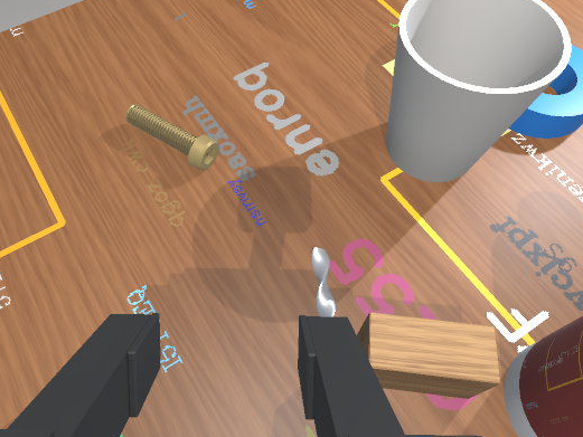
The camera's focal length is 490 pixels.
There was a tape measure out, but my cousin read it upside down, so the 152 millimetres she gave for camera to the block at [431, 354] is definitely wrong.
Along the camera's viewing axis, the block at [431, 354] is 193 millimetres out.
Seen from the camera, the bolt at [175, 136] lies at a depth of 267 millimetres.
